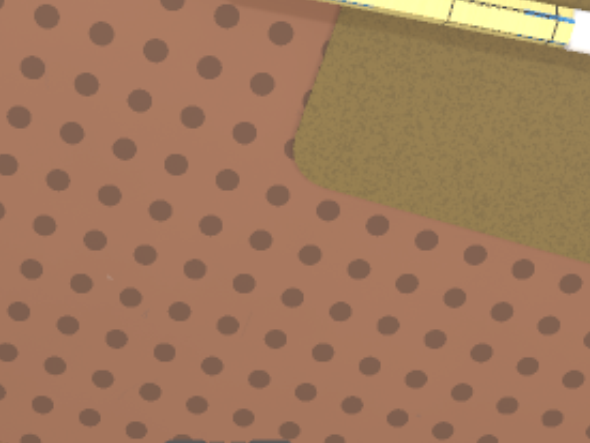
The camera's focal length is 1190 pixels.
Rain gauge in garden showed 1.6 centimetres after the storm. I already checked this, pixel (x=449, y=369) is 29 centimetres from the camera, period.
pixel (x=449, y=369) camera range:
29 centimetres
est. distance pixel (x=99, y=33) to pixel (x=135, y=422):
10 centimetres
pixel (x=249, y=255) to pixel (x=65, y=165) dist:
5 centimetres
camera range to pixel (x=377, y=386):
29 centimetres
